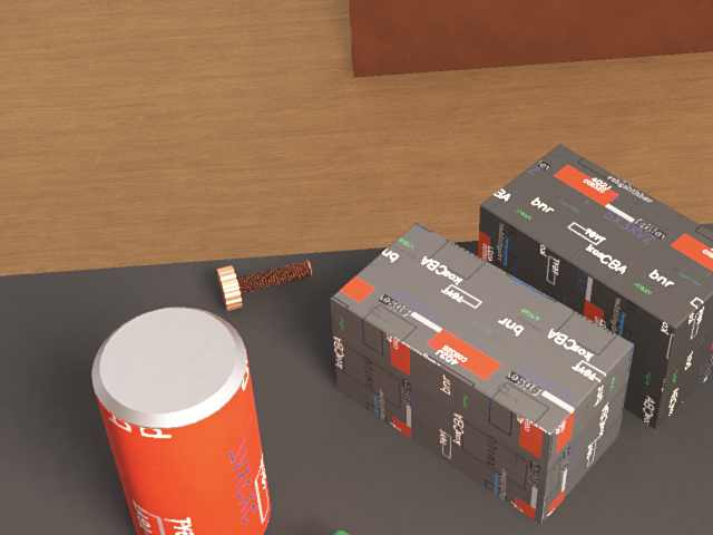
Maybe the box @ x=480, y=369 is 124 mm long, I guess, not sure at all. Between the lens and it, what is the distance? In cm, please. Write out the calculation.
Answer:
Real size ≈ 15.1 cm
Opposite edges: (352, 279), (607, 447)
Size in pixels = √((607 - 352)² + (447 - 279)²) = 305 px
Focal length ≈ 1350 px
Distance = focal length · real size / size in pixels = 1350 · 15.1 / 305 = 66.8 cm
